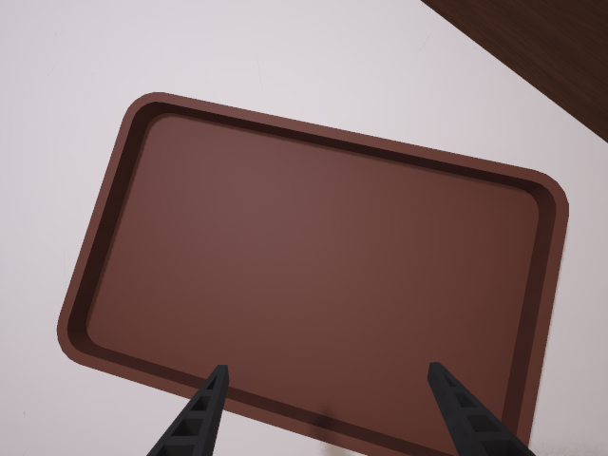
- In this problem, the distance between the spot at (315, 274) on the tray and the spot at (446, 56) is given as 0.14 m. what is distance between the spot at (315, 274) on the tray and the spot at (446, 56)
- It comes to 0.14 m.
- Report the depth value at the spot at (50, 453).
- The camera is 0.171 m from the spot at (50, 453).
